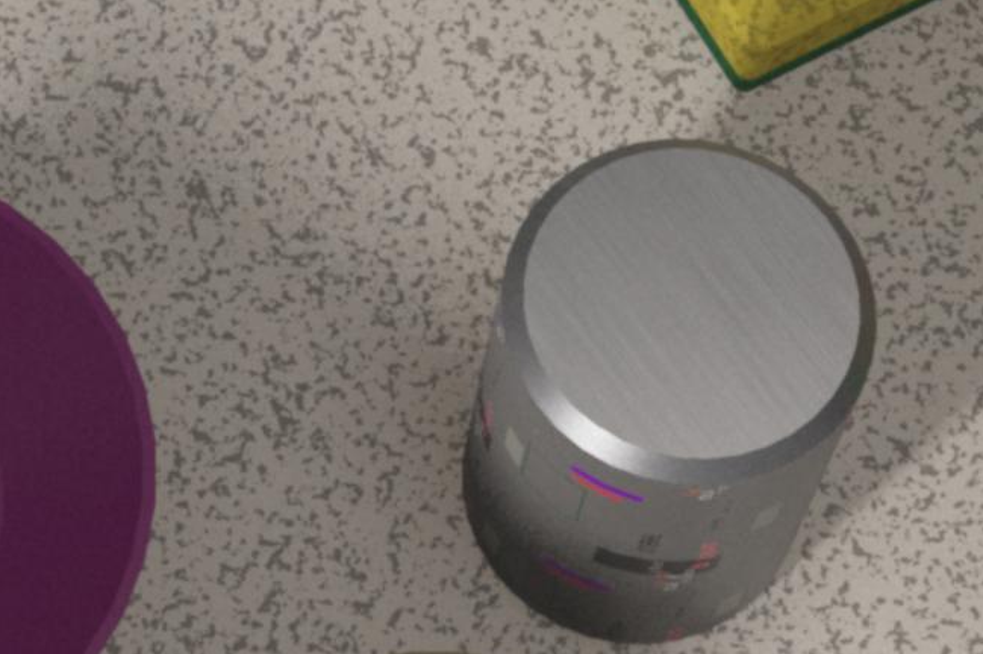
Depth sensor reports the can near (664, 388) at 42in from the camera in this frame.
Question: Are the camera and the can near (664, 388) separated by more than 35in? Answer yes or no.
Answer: yes

